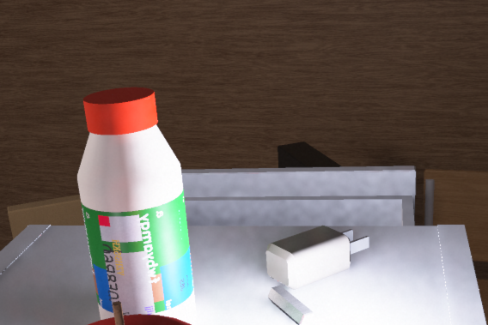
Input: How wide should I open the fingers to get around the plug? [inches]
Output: 1in.
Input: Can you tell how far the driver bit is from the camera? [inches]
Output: 13.8in.
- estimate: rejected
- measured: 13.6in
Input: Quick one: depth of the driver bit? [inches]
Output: 13.6in.
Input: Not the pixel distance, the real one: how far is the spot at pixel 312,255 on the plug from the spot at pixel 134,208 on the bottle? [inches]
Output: 4in.
